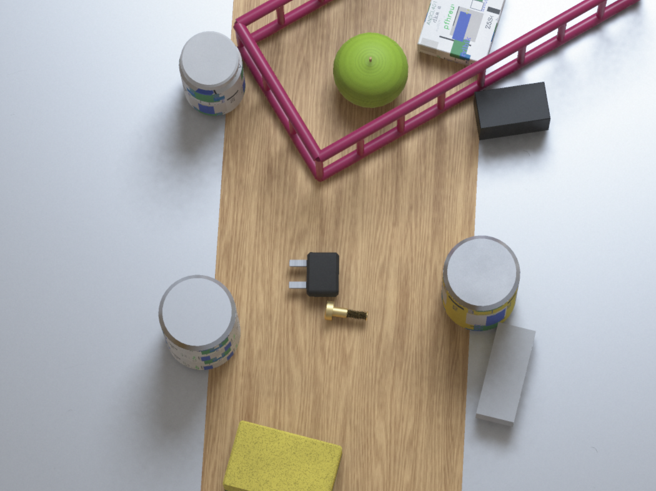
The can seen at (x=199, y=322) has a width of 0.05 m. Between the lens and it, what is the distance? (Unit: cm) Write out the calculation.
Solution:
True size = 5.0 cm (given)
Edge pixels: (164, 334), (236, 310)
Apparent size = sqrt((236 - 164)^2 + (334 - 310)^2) = 76 px
Focal length: about 3380 px
Distance from the camera = focal length * true size / apparent size = 3380 * 5.0 / 76 = 222.4 cm
